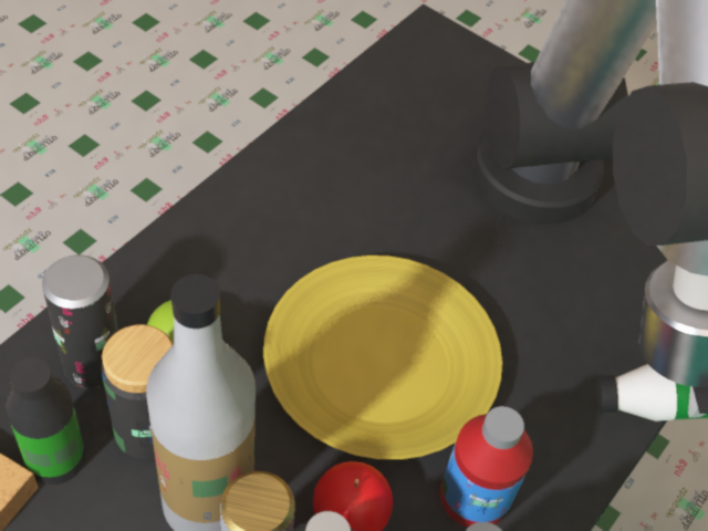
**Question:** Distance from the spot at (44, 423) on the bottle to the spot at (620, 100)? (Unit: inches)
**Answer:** 23.9 in.

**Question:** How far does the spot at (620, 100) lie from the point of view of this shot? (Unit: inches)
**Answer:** 40.5 in.

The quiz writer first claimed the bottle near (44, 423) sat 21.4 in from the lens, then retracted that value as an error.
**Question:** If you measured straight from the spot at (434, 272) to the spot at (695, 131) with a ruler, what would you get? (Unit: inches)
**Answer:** 16.5 in.

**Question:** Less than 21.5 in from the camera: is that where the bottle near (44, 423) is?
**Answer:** No.

